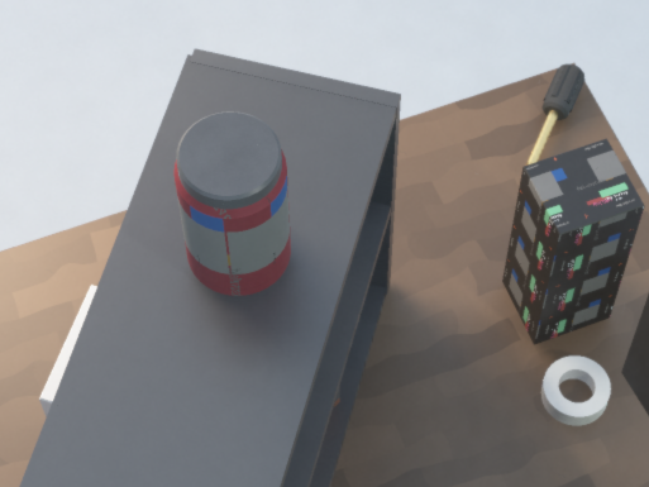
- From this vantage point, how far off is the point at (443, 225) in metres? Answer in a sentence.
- Along the camera's viewing axis, the point at (443, 225) is 1.527 m out.
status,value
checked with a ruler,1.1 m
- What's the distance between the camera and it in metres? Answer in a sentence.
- Measured from the camera, the point at (443, 225) is 1.1 m away.
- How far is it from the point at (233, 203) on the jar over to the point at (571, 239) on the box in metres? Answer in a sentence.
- As the crow flies, the point at (233, 203) on the jar to the point at (571, 239) on the box is 0.265 m.
